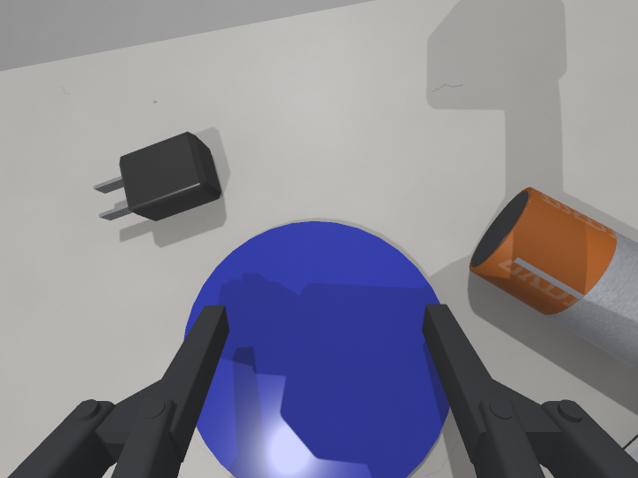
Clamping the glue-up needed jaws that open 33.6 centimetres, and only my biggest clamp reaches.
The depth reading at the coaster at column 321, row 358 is 12.8 centimetres.
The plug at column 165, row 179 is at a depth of 13.2 centimetres.
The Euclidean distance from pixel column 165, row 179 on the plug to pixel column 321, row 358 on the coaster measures 9 centimetres.
